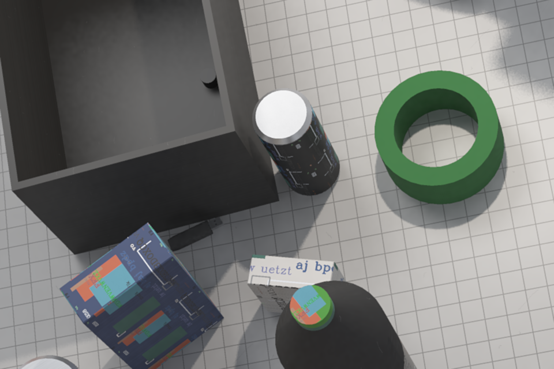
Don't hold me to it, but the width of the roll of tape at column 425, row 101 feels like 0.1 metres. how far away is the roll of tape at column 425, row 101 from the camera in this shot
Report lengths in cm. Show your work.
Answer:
Real size ≈ 10.9 cm
Endpoints: (383, 161), (497, 113)
Size in the image = sqrt((497 - 383)^2 + (161 - 113)^2) = 124 px
Focal length ≈ 1920 px
Depth = focal length * real size / size in the image = 1920 * 10.9 / 124 = 168.8 cm
